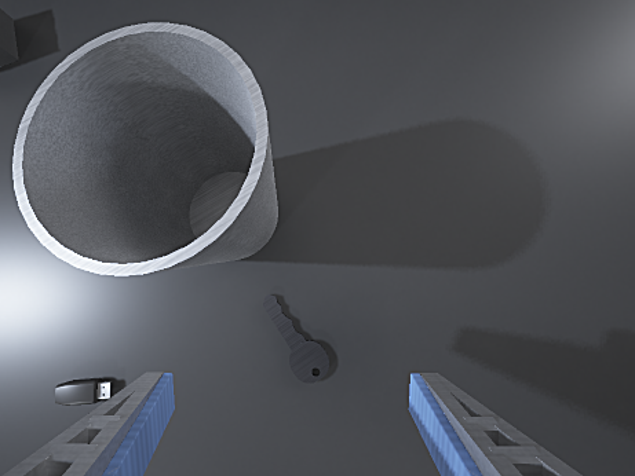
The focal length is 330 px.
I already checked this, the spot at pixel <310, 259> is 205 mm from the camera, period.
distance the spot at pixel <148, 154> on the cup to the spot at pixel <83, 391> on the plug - 145 mm.
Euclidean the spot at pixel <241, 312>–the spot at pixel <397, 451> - 112 mm.
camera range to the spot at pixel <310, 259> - 205 mm.
